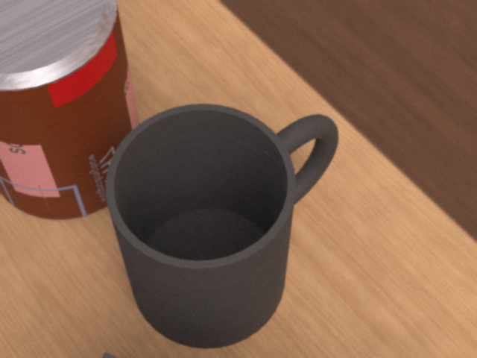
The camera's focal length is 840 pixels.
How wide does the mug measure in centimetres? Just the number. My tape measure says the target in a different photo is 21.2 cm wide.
7.4
